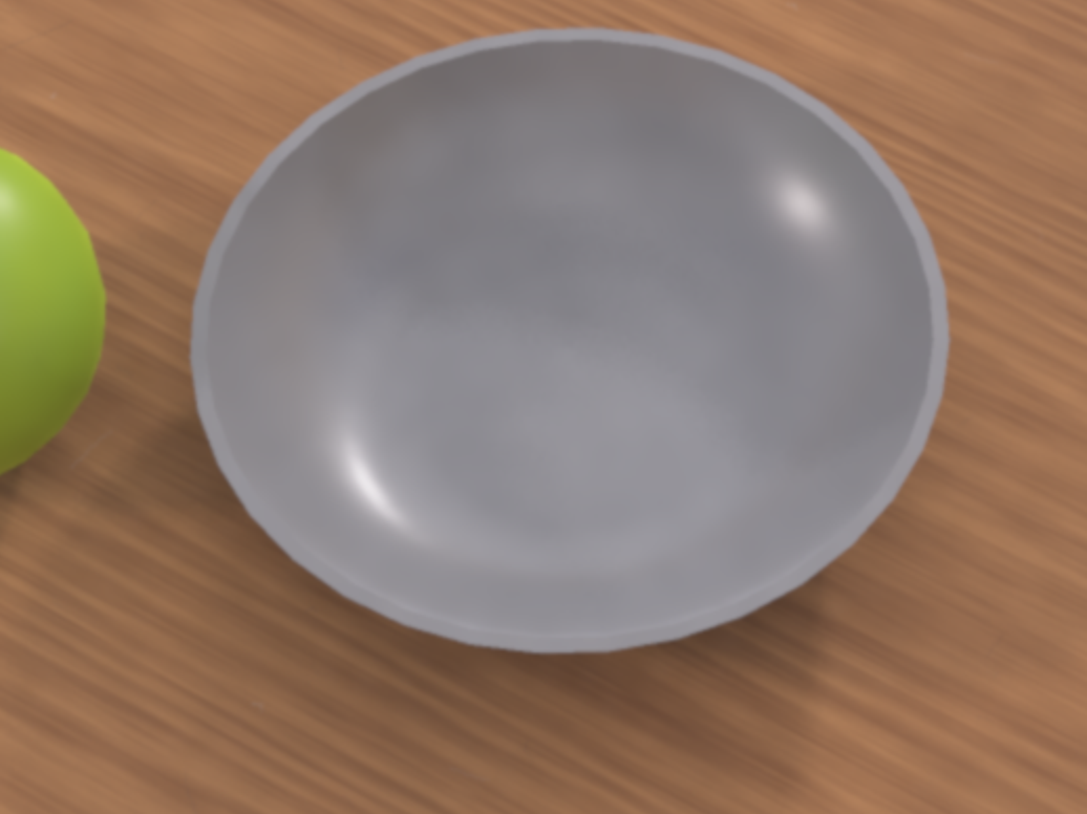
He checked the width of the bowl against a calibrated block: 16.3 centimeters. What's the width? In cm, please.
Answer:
16.3 centimeters
